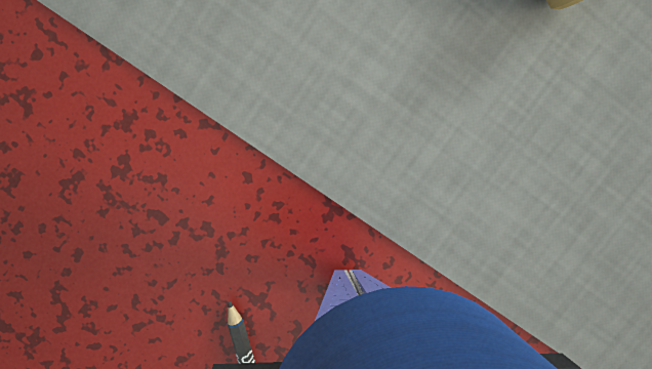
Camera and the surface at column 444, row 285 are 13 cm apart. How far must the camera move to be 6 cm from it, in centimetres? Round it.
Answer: 7
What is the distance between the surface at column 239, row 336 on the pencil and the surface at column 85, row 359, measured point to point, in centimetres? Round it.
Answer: 6
